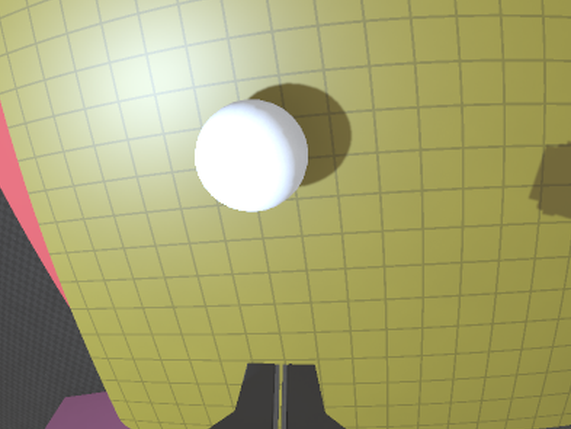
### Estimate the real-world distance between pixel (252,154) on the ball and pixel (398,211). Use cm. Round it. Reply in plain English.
10 cm or so.

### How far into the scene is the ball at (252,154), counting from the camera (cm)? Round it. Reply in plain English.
Estimated at 22 cm.

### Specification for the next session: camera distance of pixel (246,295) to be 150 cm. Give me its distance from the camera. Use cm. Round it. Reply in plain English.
Pixel (246,295) sits about 32 cm away.

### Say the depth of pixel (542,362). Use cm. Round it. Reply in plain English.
31 cm from the camera.

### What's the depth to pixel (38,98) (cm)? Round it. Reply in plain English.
Around 28 cm.

